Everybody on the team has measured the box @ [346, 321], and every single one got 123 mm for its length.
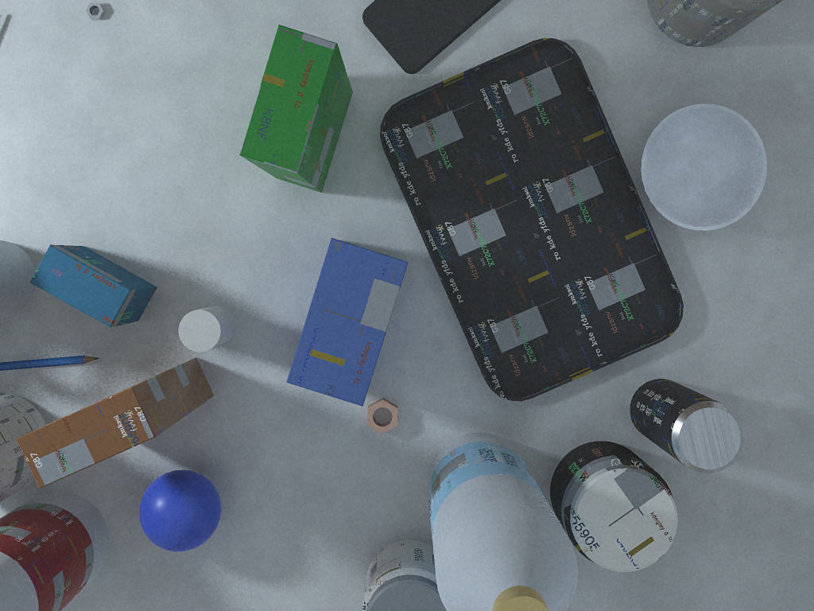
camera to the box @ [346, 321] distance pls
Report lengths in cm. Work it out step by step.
Real size = 12.3 cm, as given
Opposite edges: (324, 394), (369, 250)
Size in the image = sqrt((369 - 324)^2 + (394 - 250)^2) = 151 px
Focal length: about 920 px
Depth = focal length * real size / size in the image = 920 * 12.3 / 151 = 74.9 cm
